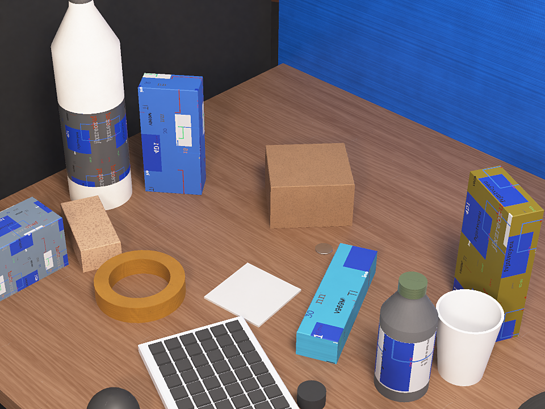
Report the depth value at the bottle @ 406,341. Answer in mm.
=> ~1061 mm
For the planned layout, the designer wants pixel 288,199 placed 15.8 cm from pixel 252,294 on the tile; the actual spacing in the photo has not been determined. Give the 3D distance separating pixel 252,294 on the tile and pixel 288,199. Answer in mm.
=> ~156 mm
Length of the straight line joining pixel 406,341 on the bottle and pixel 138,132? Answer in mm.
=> ~730 mm
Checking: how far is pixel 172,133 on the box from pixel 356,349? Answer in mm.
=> ~407 mm
